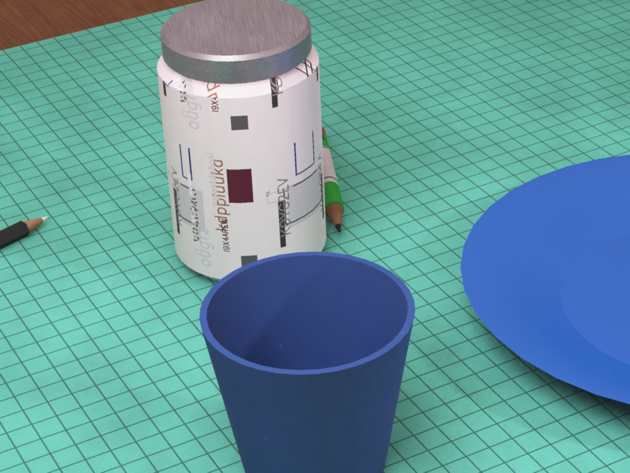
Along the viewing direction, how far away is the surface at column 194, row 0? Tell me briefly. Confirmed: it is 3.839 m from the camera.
3.839 m.
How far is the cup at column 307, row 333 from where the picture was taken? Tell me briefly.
That's 0.935 m.
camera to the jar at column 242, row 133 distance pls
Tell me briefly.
1.015 m from the camera.
